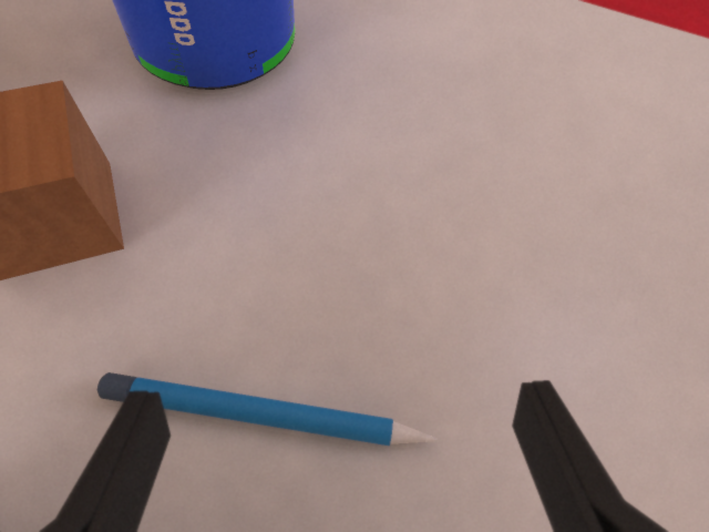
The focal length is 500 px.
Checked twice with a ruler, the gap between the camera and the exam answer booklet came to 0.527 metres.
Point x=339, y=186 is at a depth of 0.197 metres.
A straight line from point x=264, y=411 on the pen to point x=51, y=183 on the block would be 0.089 metres long.
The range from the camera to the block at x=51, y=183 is 0.143 metres.
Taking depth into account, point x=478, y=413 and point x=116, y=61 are 0.21 metres apart.
